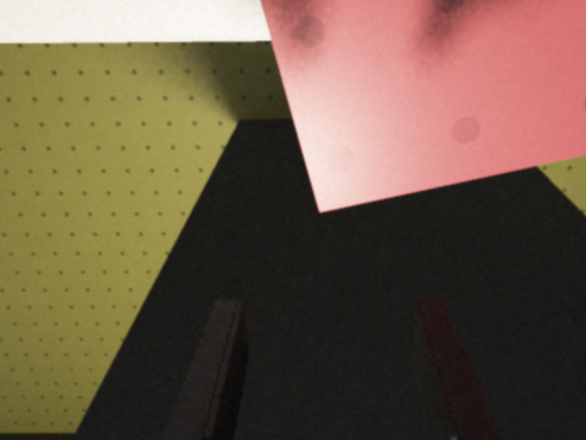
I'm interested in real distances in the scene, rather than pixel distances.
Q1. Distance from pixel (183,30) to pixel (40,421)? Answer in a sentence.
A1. A string stretched from pixel (40,421) to pixel (183,30) would measure 1.737 m.

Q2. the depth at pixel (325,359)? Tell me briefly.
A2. The z-distance from the camera to pixel (325,359) is 0.443 m.

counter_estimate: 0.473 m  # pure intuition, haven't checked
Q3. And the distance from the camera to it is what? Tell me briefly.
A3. Pixel (325,359) has a depth from the camera of 0.443 m.

